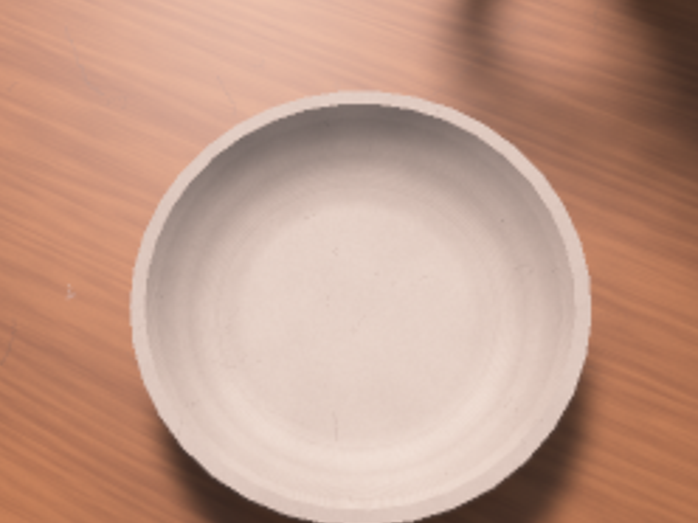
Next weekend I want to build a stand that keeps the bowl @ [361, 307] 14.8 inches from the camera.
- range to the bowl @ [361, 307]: 8.4 inches
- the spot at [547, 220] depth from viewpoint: 8.1 inches
